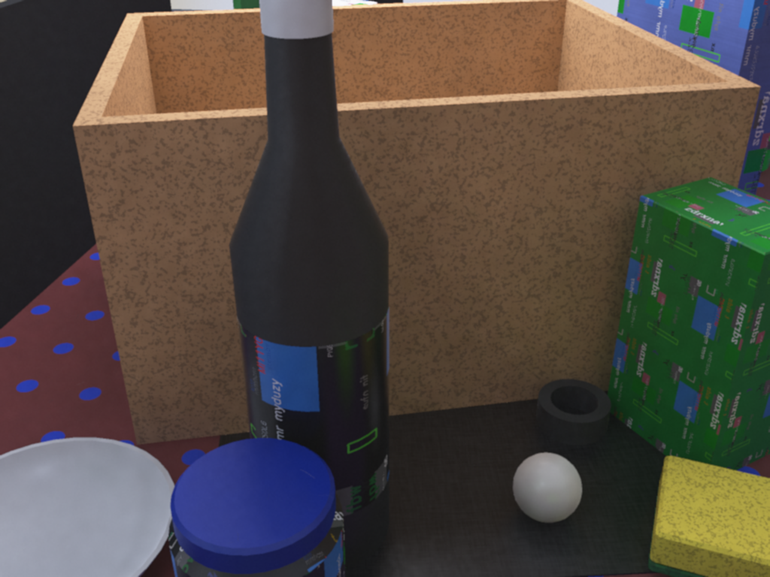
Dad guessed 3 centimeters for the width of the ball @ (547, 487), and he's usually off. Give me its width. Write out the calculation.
Distance from the camera ≈ 46.7 cm
Opposite edges: (513, 487), (581, 487)
Size in the image = 581 - 513 = 68 px
Focal length ≈ 810 px
Physical size = distance from the camera * size in the image / focal length = 46.7 * 68 / 810 = 3.9 cm
